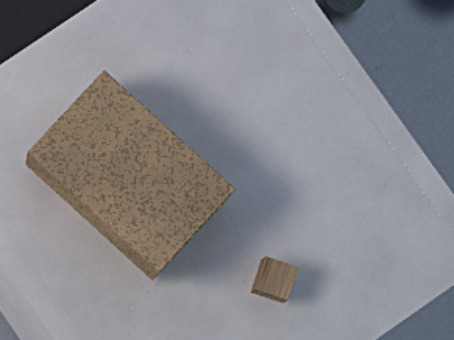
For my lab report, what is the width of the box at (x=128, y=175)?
roughly 0.08 m
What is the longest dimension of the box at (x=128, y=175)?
roughly 0.12 m
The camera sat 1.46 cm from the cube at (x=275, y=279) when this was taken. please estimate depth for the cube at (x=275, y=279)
It looks closer to 1.46 m, so I'd double-check that 1.46 cm.
